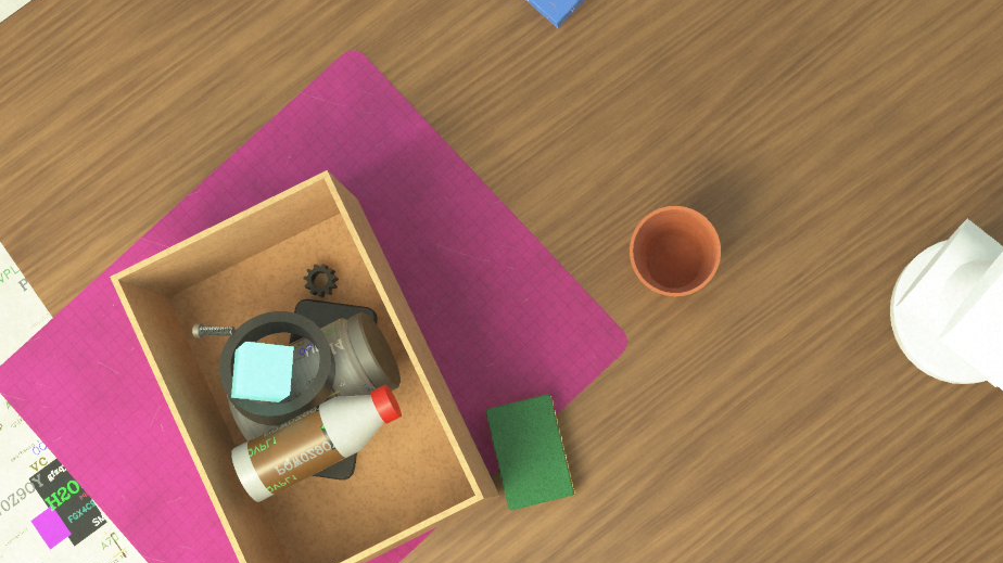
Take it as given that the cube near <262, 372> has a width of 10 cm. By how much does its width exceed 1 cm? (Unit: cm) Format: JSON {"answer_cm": 9}
